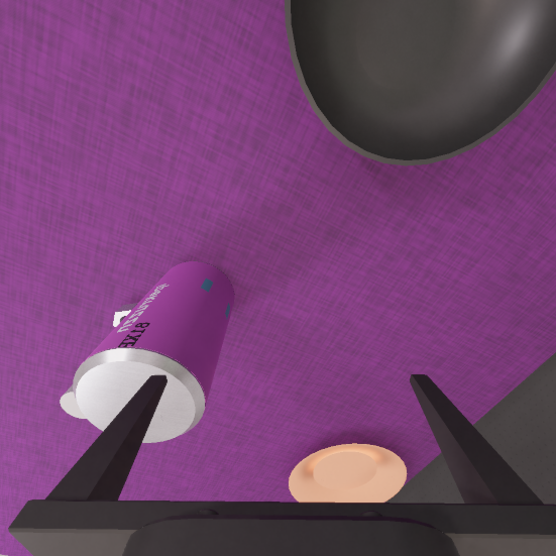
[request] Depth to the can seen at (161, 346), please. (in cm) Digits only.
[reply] 12.8
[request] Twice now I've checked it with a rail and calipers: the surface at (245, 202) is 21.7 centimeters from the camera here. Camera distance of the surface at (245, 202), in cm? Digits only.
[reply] 21.7
